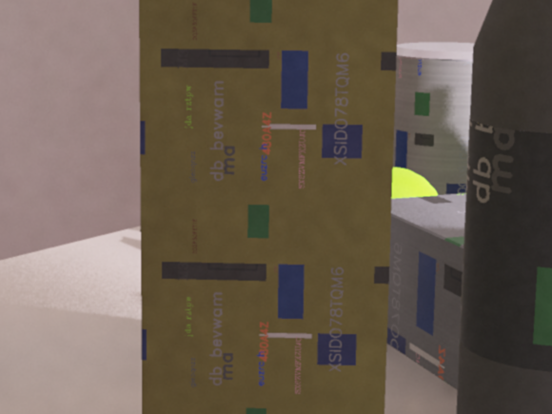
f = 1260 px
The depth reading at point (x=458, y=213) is 53.9 centimeters.
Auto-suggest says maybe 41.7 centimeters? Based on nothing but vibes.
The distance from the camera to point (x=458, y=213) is 53.9 centimeters.
